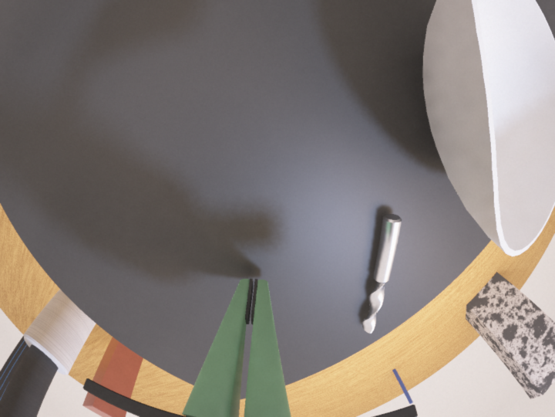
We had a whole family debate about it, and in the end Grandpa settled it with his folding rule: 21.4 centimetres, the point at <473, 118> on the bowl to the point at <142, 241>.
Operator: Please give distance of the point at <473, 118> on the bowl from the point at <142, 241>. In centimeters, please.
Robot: 21.4 cm.
